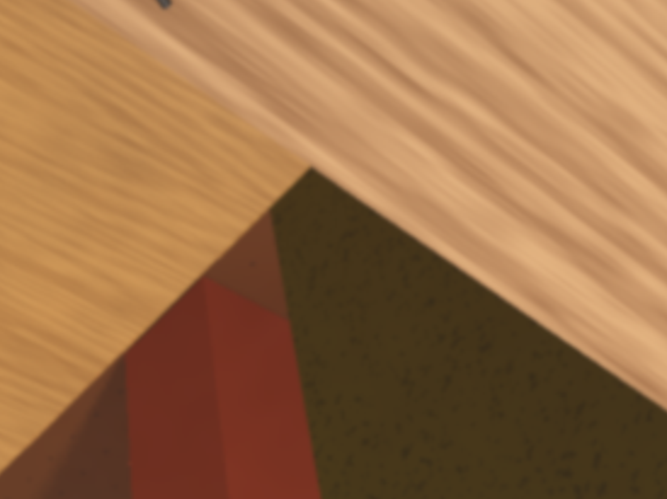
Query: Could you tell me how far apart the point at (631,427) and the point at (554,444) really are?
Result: 5 cm.
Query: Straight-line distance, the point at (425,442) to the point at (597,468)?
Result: 13.6 cm.
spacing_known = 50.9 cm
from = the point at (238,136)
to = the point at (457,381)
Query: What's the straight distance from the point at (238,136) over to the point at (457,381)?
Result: 50.9 cm.
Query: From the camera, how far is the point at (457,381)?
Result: 86.5 cm.
